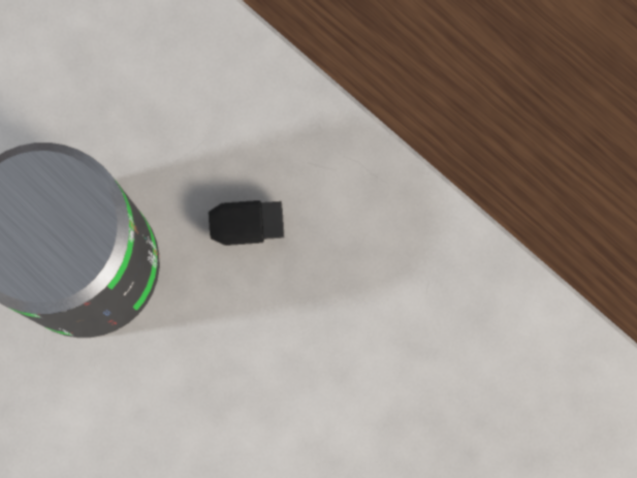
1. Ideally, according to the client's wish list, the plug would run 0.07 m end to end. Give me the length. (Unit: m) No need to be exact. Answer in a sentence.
The true length of the plug, not its pixel size, is 0.03 m.
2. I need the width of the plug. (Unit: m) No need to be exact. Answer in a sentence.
For the plug, the width is 0.02 m.
